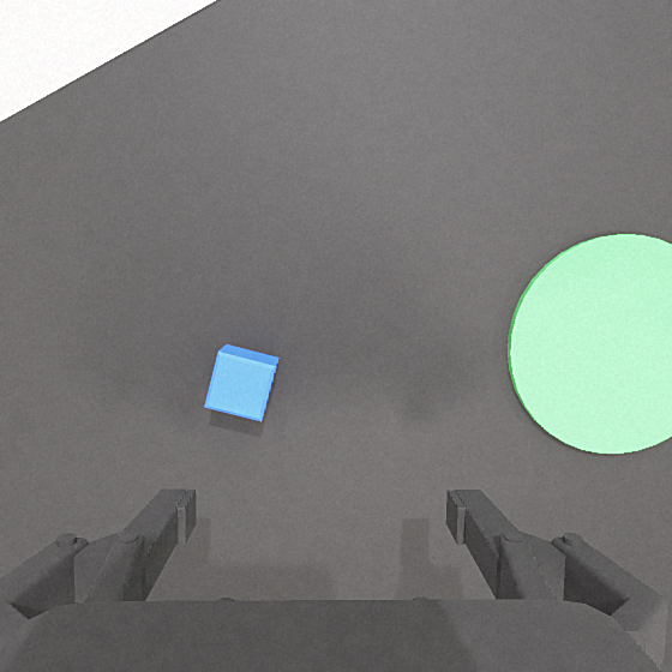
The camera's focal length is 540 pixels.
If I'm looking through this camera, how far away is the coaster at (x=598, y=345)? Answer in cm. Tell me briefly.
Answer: The distance from the camera to the coaster at (x=598, y=345) is 22.8 centimetres.
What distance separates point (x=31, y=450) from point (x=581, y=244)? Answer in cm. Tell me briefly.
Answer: Point (x=31, y=450) and point (x=581, y=244) are 24.4 centimetres apart.
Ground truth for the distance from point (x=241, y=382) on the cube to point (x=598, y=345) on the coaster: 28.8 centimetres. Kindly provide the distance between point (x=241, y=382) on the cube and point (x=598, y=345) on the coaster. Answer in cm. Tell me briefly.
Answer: Point (x=241, y=382) on the cube and point (x=598, y=345) on the coaster are 28.8 centimetres apart.
